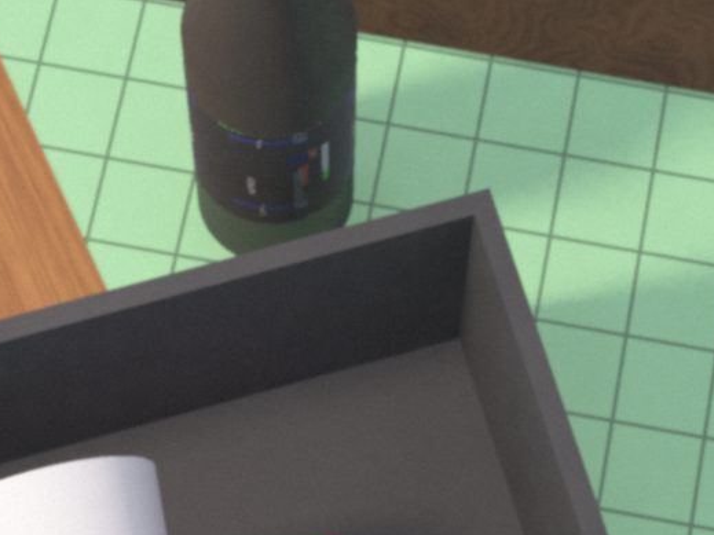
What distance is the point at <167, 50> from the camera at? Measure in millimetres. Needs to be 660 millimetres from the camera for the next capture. 1102
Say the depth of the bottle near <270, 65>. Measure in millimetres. 925
